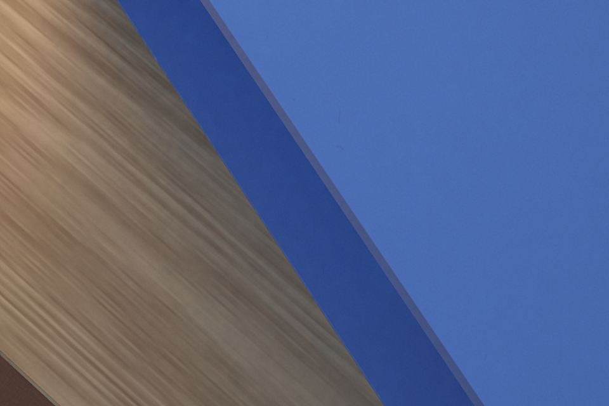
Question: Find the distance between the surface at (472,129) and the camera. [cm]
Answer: 28.2 cm

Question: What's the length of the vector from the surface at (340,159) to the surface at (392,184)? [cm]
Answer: 1.5 cm

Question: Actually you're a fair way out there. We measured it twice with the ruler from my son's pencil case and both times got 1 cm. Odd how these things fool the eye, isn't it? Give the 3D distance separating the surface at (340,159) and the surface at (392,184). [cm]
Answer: 1 cm

